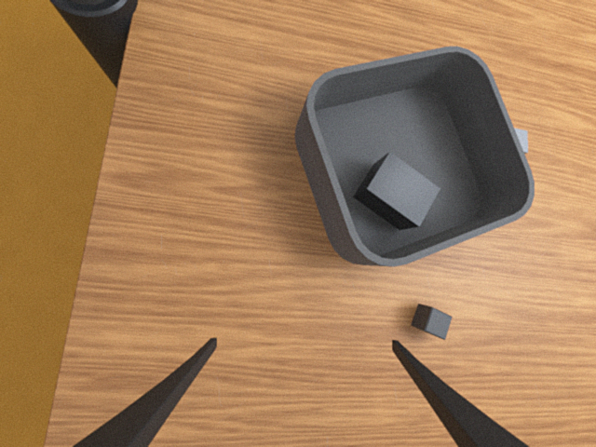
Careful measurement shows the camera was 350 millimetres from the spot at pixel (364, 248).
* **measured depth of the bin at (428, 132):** 497 millimetres
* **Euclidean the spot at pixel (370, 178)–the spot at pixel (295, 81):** 213 millimetres
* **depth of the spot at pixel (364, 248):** 350 millimetres
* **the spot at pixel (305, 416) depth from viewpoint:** 398 millimetres
